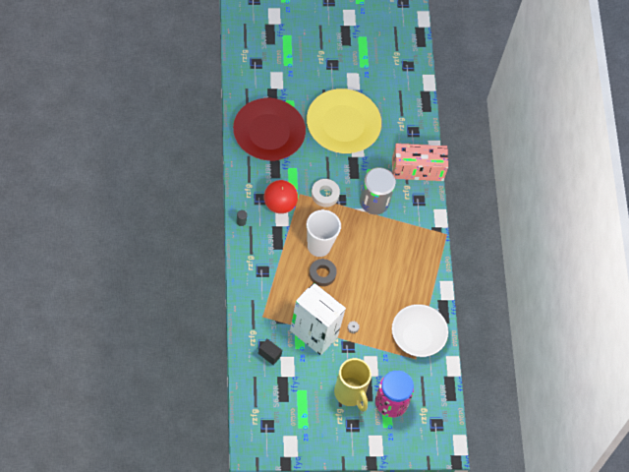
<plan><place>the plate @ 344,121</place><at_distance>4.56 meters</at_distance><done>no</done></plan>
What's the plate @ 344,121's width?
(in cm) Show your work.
Depth ≈ 416.2 cm
Edges: (307, 120), (380, 120)
Size in the image = 380 − 307 = 73 px
Focal length ≈ 1680 px
Physical size = depth × size in the image ÷ focal length = 416.2 × 73 ÷ 1680 = 18.1 cm
